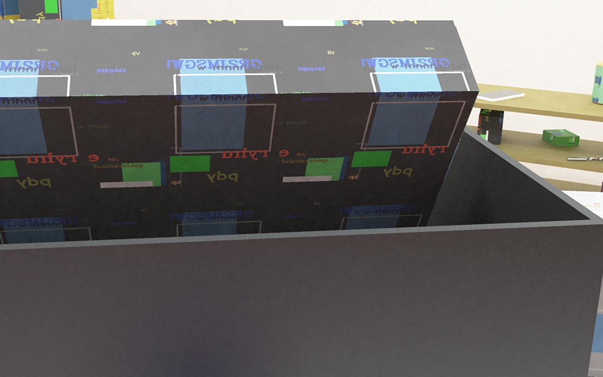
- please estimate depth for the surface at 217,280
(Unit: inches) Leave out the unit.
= 13.9
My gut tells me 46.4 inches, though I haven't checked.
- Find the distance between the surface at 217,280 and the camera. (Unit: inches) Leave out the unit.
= 13.9
